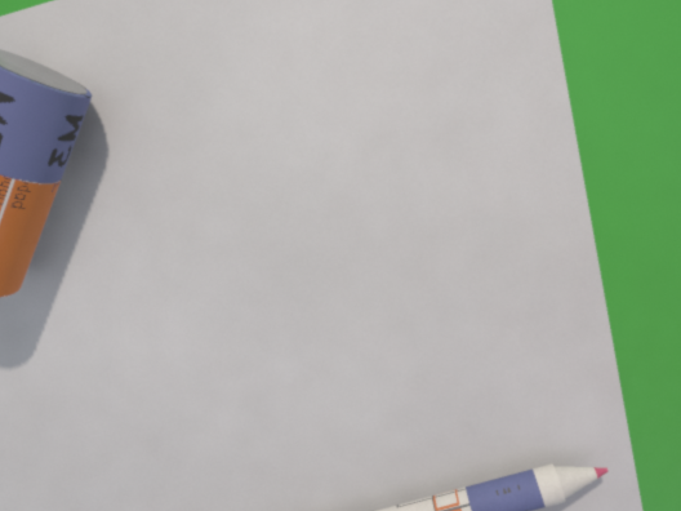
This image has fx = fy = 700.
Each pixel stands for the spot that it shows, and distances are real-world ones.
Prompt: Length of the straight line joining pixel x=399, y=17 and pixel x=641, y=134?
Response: 6 cm.

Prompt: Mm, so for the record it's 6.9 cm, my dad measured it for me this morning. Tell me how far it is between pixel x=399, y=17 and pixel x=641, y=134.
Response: 6.9 cm.

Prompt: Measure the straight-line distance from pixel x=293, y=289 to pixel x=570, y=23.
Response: 10 cm.

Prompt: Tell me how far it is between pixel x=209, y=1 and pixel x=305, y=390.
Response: 10.9 cm.

